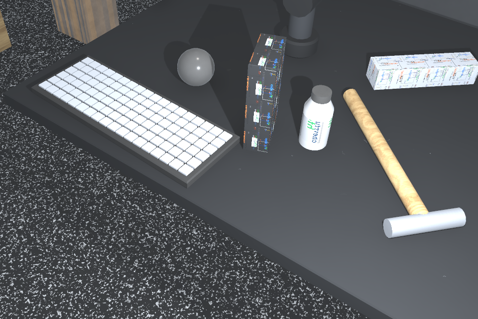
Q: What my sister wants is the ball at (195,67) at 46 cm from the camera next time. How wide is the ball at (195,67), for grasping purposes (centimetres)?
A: 6.5 cm
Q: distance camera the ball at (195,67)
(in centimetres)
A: 88.9 cm
